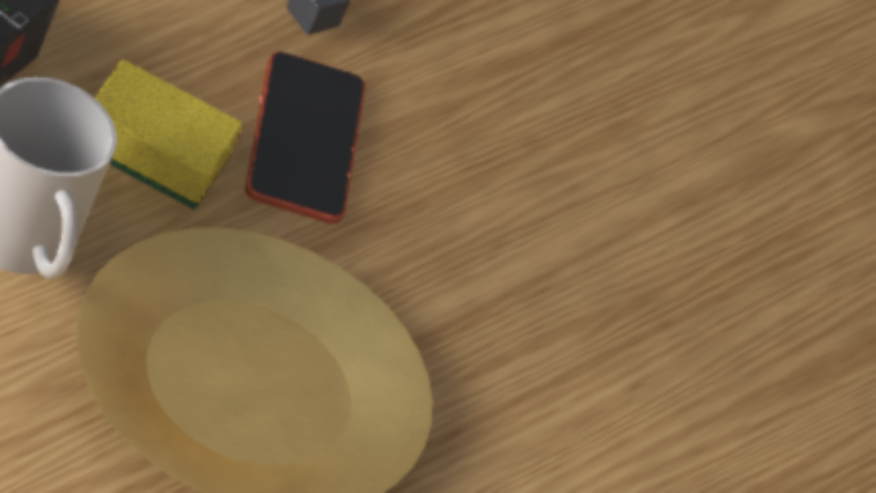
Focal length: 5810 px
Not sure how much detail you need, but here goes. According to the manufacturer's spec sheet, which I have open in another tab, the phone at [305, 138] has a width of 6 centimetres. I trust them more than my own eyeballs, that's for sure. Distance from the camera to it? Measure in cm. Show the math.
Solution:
Real span = 6.0 cm (your figure)
Endpoints: (257, 129), (354, 146)
Span in pixels = √((354 - 257)² + (146 - 129)²) = 98 px
Distance = focal length · real span / span in pixels = 5810 · 6.0 / 98 = 355.7 cm
